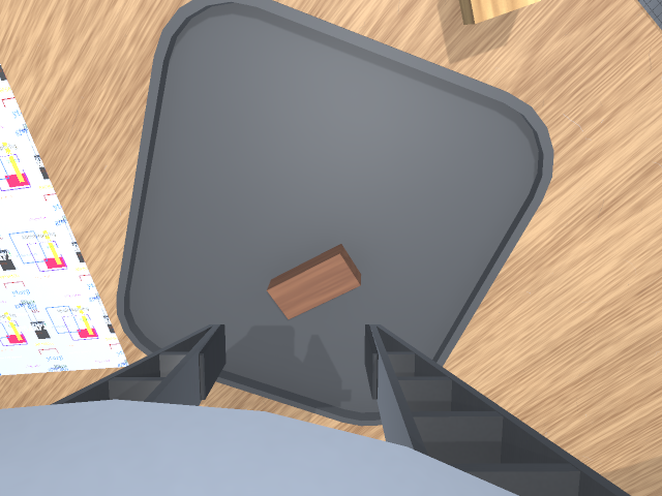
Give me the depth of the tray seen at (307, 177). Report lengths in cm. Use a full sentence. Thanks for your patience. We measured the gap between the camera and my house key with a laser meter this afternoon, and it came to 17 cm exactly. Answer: The camera sees the tray seen at (307, 177) at a depth of 33 cm.
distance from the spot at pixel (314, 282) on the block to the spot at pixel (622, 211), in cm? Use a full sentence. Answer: A string stretched from the spot at pixel (314, 282) on the block to the spot at pixel (622, 211) would measure 23 cm.
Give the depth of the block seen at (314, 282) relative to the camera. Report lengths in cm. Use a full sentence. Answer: The distance from the camera to the block seen at (314, 282) is 34 cm.
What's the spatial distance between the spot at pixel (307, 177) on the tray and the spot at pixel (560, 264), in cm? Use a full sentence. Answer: The segment joining the spot at pixel (307, 177) on the tray and the spot at pixel (560, 264) has a length of 20 cm.
